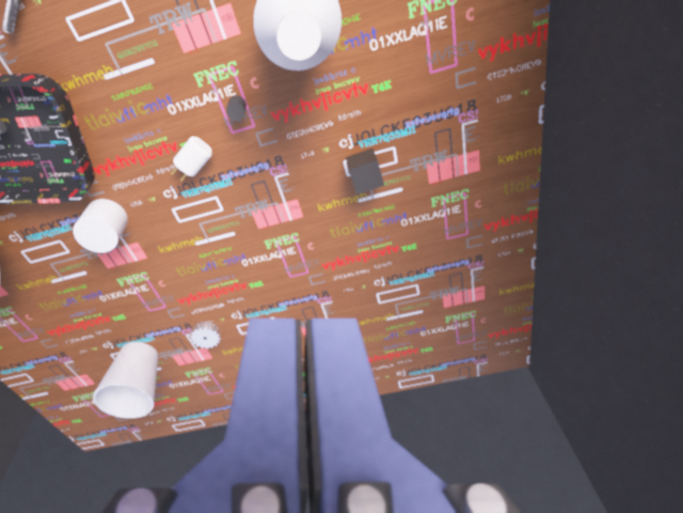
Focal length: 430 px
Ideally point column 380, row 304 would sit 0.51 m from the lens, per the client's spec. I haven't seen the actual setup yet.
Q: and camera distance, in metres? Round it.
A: Relative to the camera, point column 380, row 304 sits at a depth of 0.68 m.
